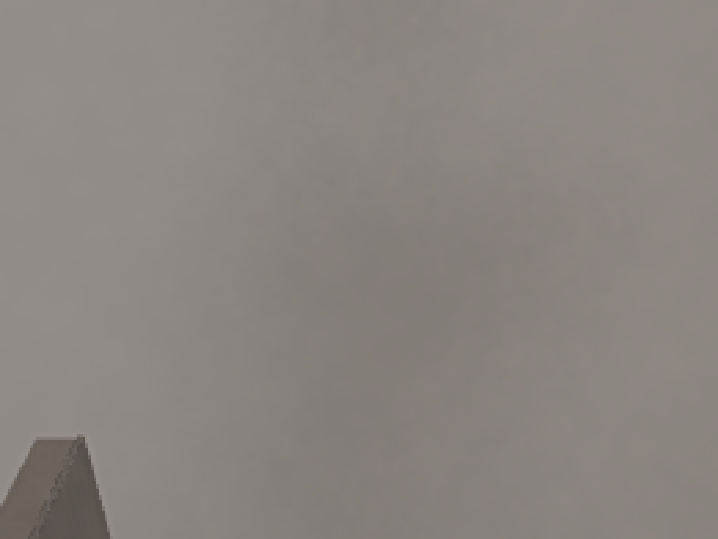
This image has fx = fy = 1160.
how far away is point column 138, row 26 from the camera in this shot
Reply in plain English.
The z-distance from the camera to point column 138, row 26 is 0.384 m.
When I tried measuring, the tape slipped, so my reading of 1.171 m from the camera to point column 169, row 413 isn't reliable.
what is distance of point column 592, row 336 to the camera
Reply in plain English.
The range from the camera to point column 592, row 336 is 0.44 m.
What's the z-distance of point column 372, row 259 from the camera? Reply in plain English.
The distance from the camera to point column 372, row 259 is 0.428 m.
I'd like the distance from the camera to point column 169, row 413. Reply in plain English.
Relative to the camera, point column 169, row 413 sits at a depth of 0.48 m.
